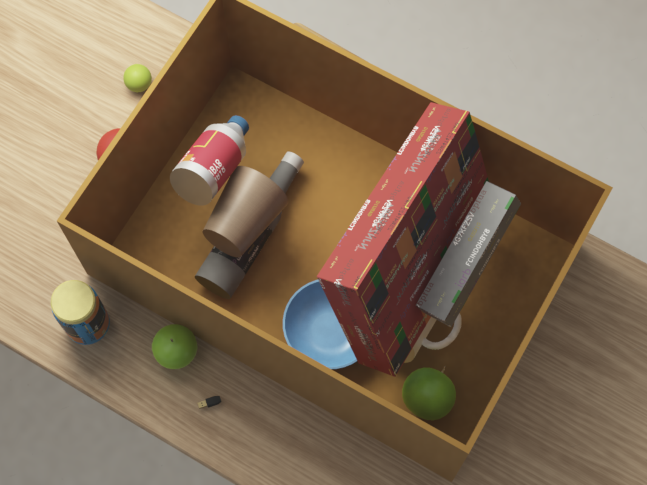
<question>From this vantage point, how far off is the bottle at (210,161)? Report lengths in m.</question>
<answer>1.68 m</answer>
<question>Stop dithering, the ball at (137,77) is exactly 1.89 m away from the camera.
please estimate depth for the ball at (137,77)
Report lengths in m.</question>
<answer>1.89 m</answer>
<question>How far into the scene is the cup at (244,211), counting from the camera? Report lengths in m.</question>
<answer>1.7 m</answer>
